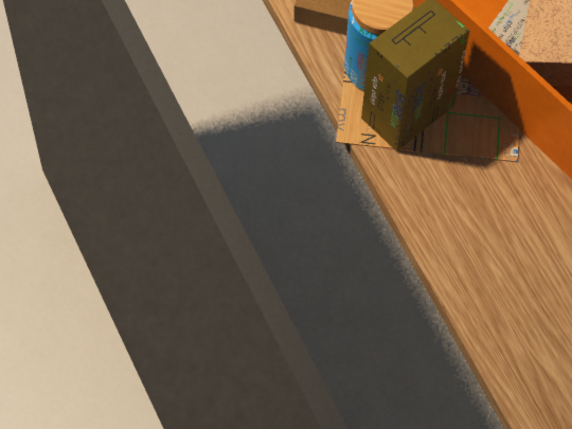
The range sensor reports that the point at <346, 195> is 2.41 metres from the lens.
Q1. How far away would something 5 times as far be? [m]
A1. 12.05 metres

